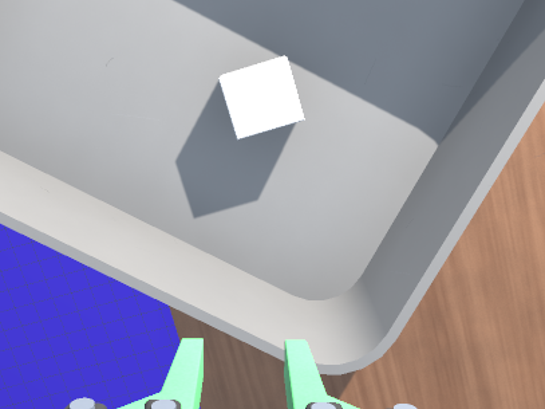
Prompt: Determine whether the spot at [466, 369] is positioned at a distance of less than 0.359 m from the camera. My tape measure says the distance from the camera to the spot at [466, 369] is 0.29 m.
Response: Yes.

